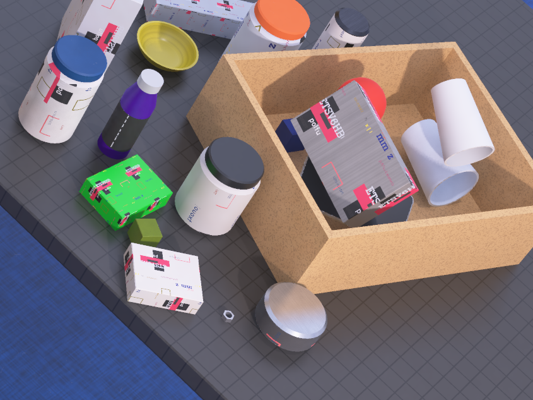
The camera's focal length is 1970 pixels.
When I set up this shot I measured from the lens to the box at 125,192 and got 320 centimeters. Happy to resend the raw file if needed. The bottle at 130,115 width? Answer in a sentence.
The physical width of the bottle at 130,115 comes out to 6 centimeters.
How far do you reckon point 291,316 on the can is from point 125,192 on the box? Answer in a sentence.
The Euclidean distance from point 291,316 on the can to point 125,192 on the box measures 33 centimeters.
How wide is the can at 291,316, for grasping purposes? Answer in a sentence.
In reality, the can at 291,316 is 11 centimeters wide.
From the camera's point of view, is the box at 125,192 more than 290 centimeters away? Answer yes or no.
Yes
